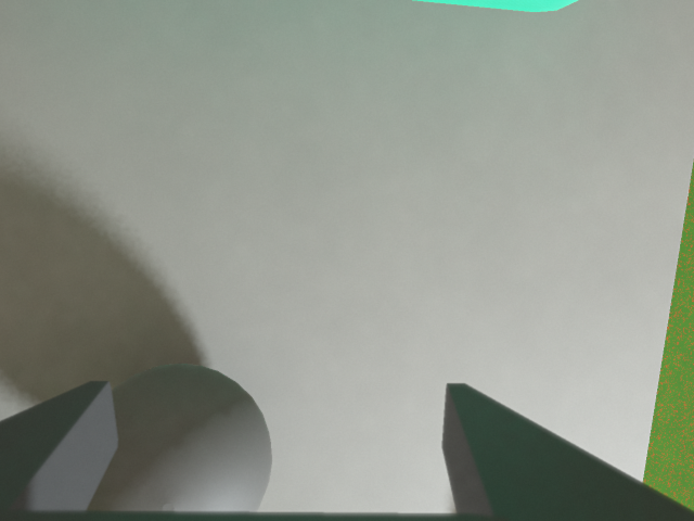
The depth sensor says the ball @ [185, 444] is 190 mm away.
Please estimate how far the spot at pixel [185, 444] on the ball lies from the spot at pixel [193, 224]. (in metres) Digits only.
0.09
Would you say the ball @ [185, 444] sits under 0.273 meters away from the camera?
yep
